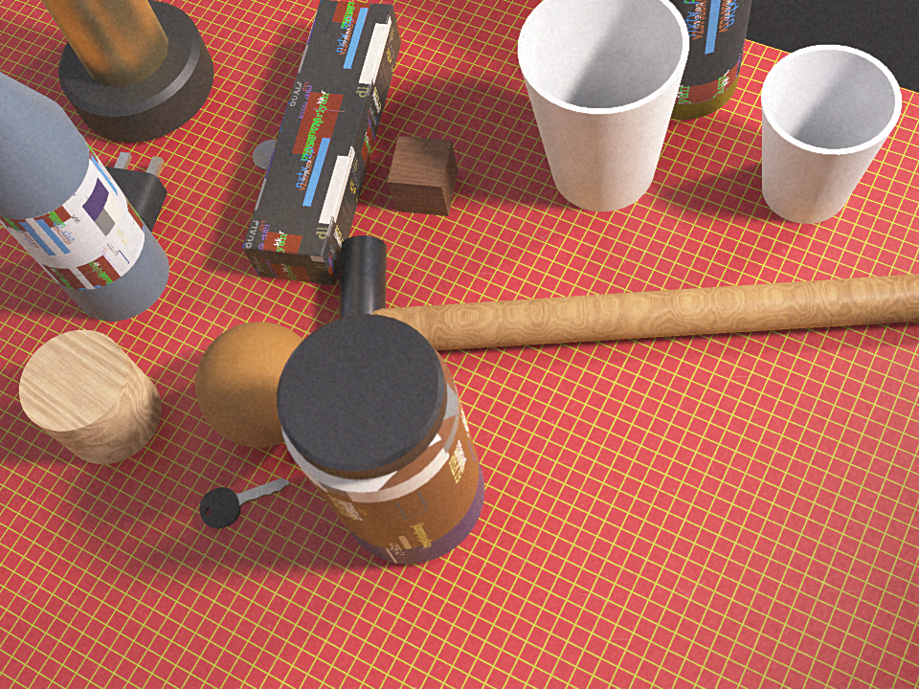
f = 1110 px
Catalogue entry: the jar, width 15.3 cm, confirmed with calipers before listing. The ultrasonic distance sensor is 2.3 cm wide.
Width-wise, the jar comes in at 15.3 cm.
